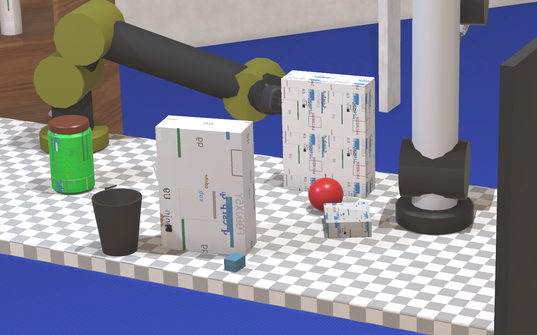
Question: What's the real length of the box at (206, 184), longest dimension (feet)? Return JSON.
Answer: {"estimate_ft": 0.7}

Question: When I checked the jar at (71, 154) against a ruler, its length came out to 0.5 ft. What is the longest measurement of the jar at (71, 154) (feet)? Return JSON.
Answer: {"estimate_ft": 0.5}

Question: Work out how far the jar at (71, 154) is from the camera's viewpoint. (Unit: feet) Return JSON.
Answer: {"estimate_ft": 9.9}

